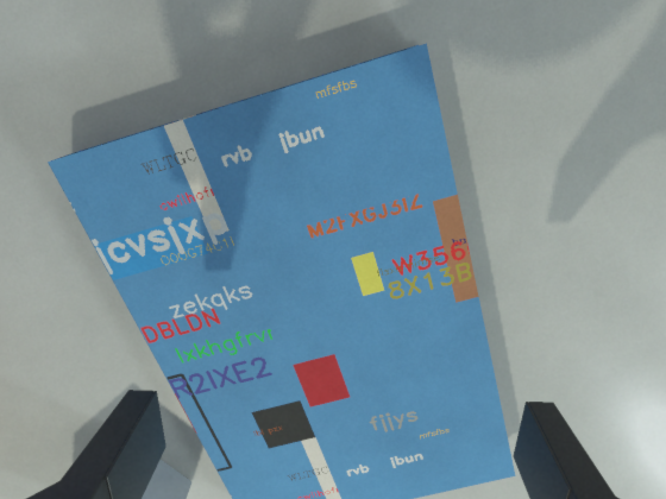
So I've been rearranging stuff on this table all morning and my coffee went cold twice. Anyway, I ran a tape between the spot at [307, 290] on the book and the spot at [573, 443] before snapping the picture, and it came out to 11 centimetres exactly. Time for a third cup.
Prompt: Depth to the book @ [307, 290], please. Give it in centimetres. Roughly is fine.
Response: 20 centimetres.

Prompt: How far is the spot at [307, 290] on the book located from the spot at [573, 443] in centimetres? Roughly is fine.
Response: 11 centimetres.

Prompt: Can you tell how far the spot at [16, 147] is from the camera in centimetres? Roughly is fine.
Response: 19 centimetres.

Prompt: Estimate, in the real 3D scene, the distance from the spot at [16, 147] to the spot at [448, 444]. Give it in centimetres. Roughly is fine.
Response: 23 centimetres.

